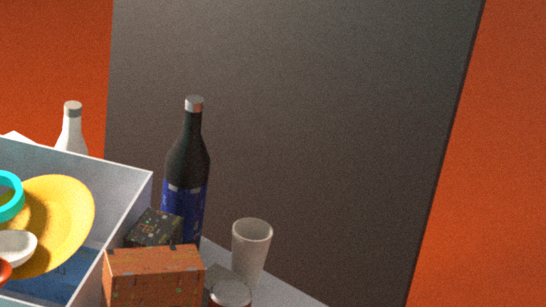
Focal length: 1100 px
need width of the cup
roughly 0.06 meters
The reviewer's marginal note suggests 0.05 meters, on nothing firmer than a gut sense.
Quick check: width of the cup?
roughly 0.06 meters
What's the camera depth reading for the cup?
roughly 1.82 meters
